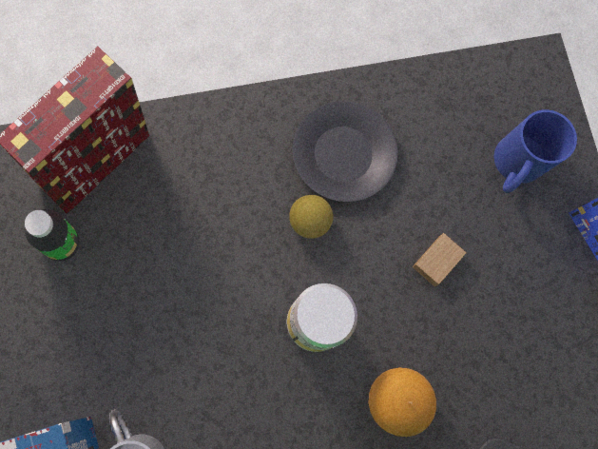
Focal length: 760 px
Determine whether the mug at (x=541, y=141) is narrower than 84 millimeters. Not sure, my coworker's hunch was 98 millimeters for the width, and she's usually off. yes
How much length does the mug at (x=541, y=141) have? 109 millimeters
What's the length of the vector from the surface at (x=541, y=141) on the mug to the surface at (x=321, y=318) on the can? 411 millimeters
